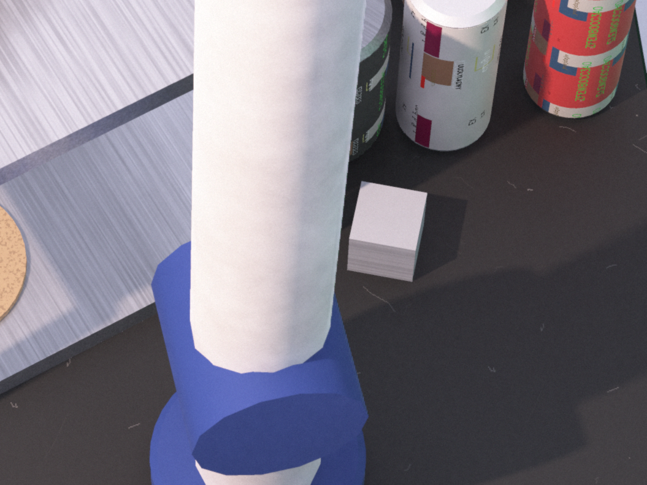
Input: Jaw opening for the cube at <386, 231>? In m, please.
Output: 0.04 m.
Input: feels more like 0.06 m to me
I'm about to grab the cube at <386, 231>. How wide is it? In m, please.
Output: 0.04 m.
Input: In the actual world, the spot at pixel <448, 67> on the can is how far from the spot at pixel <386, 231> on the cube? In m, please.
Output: 0.09 m.
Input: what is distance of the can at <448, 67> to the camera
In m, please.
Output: 1.49 m.
